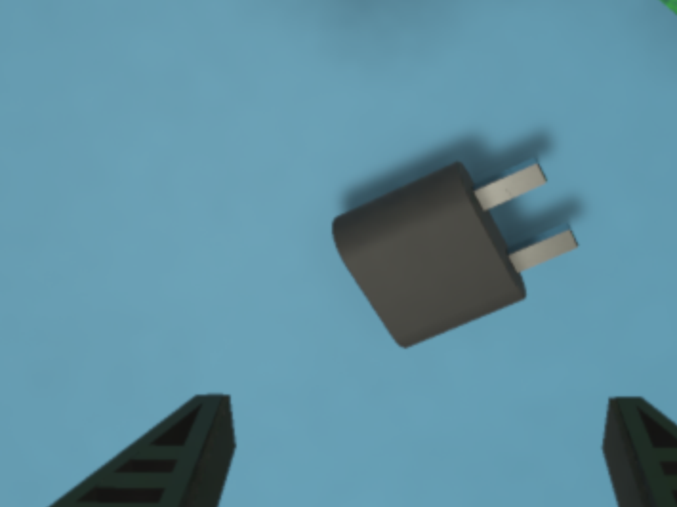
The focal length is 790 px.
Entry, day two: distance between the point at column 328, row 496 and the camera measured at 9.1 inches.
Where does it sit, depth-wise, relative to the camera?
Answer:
9.1 inches
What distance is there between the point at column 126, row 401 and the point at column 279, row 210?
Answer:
about 2.8 inches
